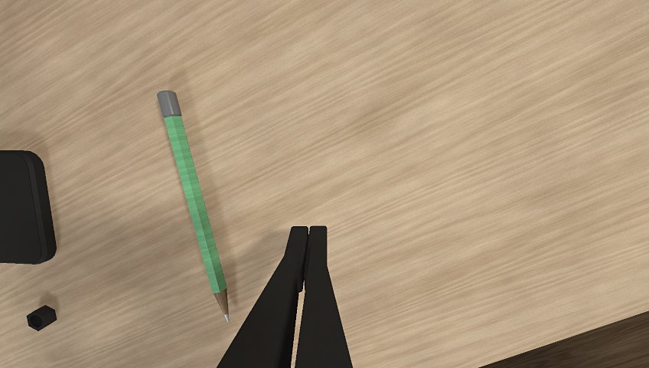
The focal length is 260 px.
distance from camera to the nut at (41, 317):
17 centimeters
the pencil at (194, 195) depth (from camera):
15 centimeters
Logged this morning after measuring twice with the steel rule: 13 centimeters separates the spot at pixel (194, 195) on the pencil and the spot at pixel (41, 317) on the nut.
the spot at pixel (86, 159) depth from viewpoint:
15 centimeters
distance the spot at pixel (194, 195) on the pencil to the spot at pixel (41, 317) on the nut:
13 centimeters
